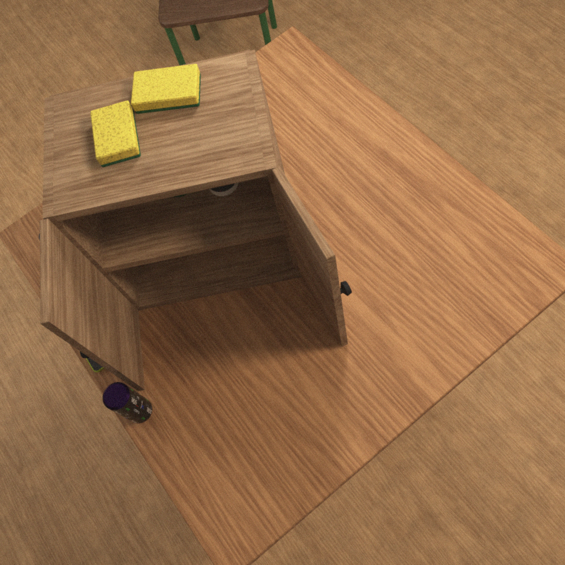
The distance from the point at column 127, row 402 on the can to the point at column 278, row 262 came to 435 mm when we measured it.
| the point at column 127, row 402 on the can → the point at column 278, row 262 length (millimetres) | 435 |
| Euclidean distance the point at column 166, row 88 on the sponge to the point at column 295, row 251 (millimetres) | 382 |
